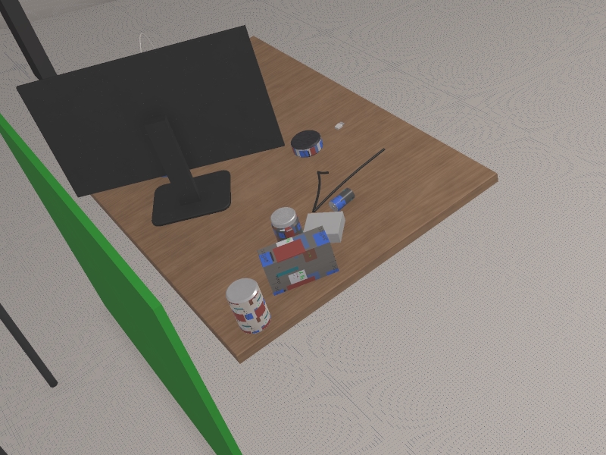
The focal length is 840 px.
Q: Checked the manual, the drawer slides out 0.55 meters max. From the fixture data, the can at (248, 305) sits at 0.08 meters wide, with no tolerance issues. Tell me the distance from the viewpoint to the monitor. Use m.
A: Roughly 2.36 meters
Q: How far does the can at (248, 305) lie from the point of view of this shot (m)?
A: Roughly 2.05 meters
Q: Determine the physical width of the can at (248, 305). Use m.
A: 0.08 meters
